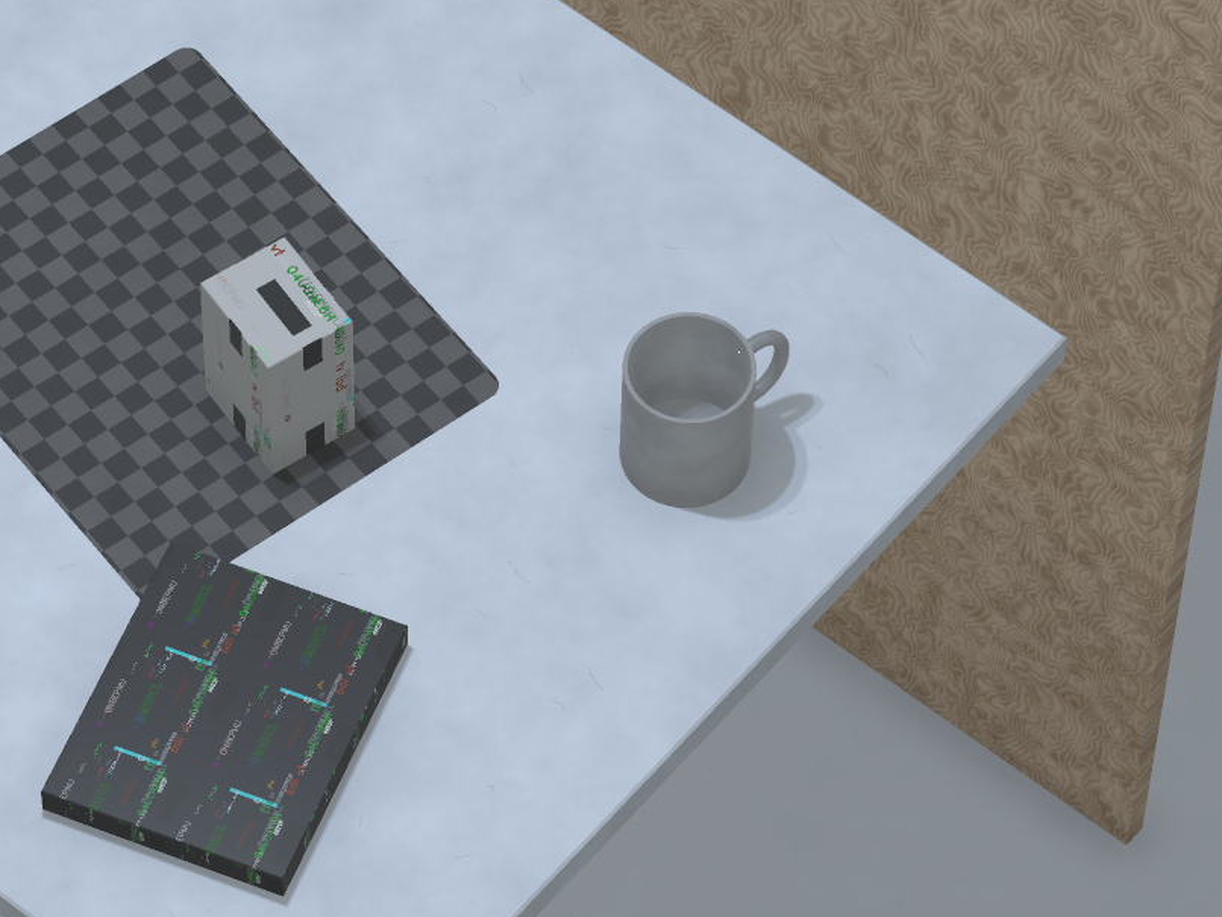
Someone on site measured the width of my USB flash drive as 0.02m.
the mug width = 0.09m
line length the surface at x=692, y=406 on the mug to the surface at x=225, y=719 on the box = 0.38m
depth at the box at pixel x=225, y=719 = 4.28m
